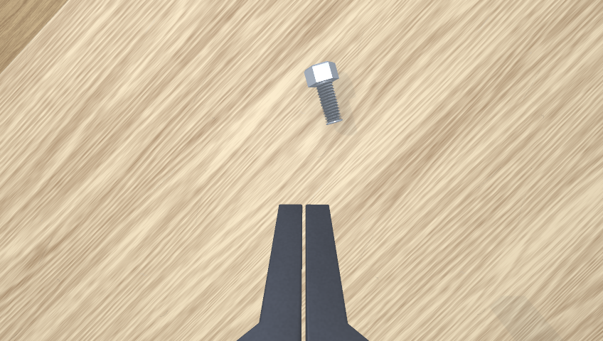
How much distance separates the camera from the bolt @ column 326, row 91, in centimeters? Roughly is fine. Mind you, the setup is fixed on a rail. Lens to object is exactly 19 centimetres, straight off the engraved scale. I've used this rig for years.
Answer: 19 centimetres.
